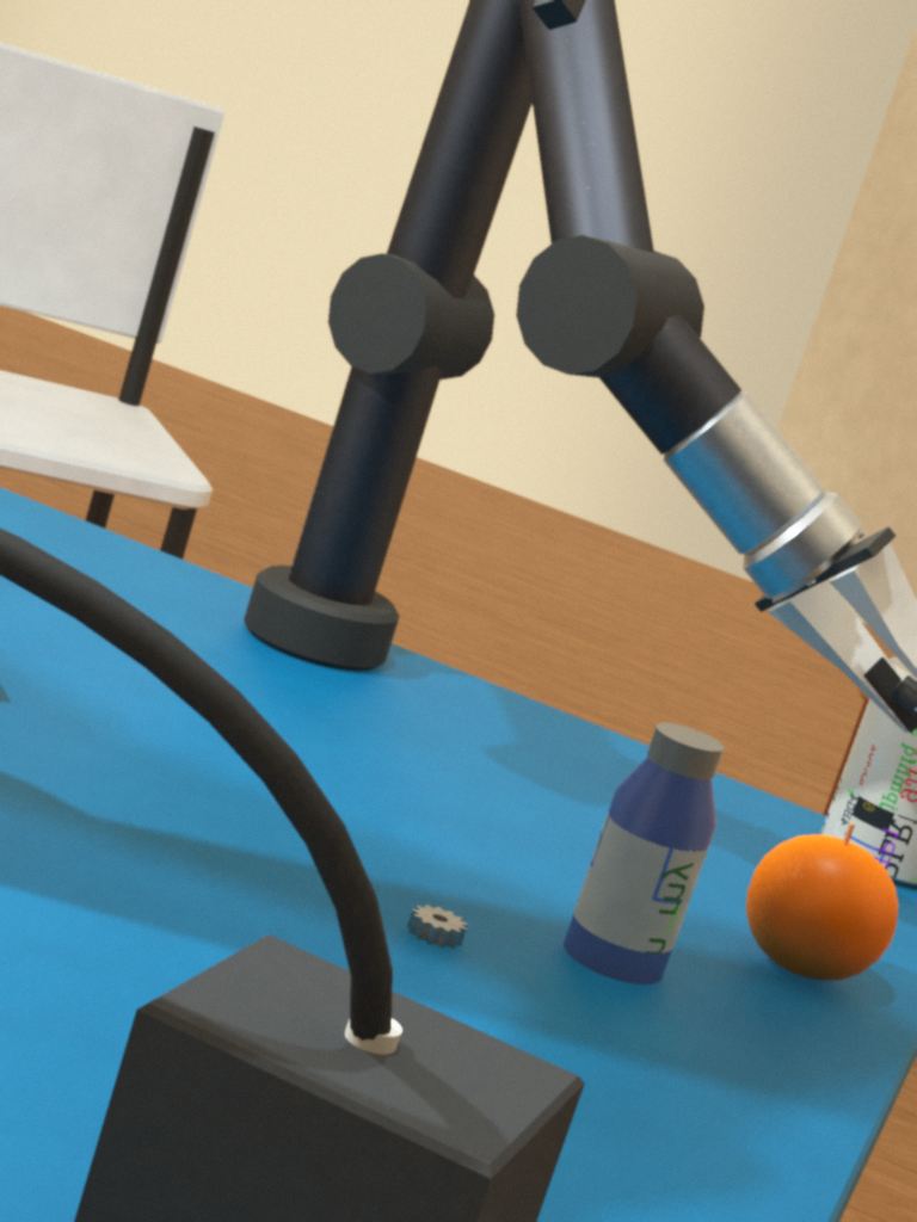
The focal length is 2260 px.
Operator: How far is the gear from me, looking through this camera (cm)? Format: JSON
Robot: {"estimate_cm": 93.1}
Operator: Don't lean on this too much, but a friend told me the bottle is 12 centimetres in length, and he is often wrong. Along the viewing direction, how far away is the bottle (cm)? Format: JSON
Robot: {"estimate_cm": 94.4}
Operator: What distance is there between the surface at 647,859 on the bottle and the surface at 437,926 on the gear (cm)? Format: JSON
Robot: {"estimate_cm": 9.2}
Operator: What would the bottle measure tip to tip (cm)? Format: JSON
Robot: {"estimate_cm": 11}
